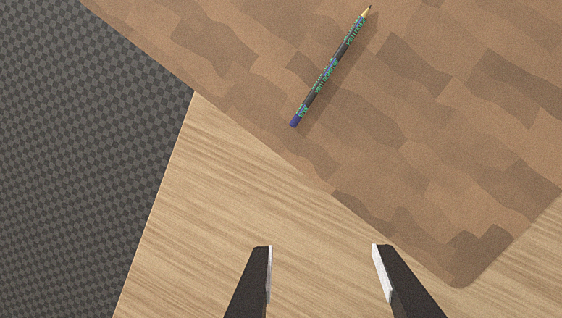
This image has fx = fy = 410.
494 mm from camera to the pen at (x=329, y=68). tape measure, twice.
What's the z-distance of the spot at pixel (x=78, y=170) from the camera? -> Approximately 1649 mm.
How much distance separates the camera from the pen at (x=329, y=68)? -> 494 mm.
